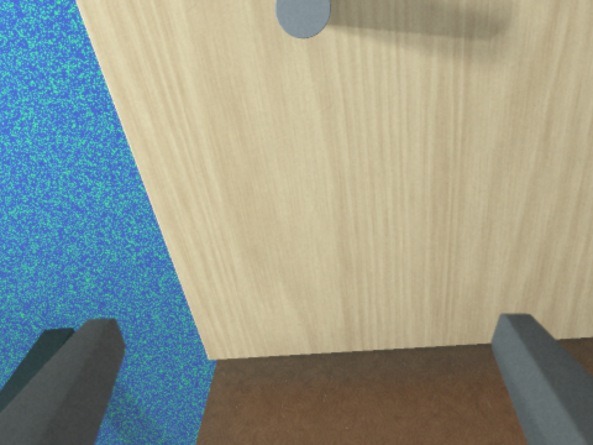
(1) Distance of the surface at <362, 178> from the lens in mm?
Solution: Depth: 483 millimetres.
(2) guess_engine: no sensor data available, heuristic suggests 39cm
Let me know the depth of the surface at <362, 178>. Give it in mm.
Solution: Close to 483 millimetres.
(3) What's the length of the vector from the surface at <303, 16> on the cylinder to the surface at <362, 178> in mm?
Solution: Looks like 200 millimetres.
